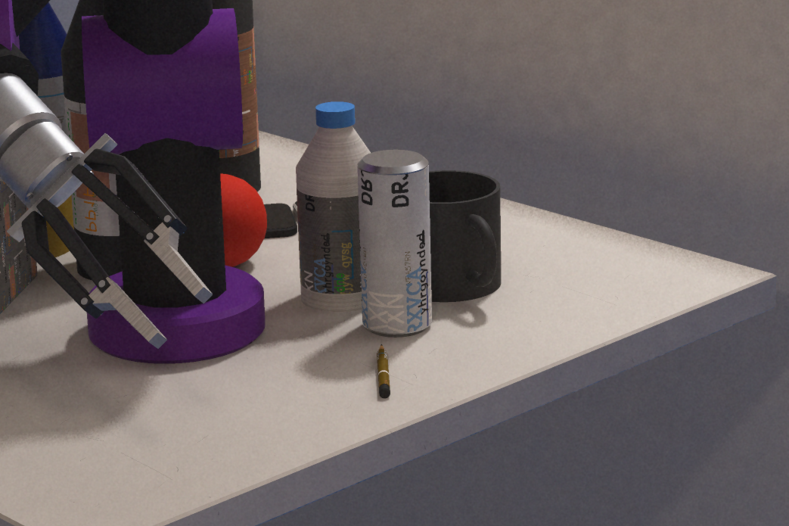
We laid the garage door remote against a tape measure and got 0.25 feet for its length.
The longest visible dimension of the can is 0.5 feet.
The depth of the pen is 5.4 feet.
